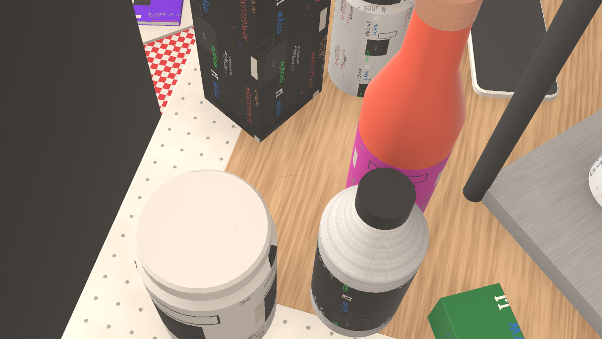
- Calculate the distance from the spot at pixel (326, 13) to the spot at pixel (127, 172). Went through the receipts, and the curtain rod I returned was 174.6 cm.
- 69.2 cm
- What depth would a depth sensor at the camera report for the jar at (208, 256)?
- 32.1 cm
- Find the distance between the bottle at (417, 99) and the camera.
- 32.5 cm
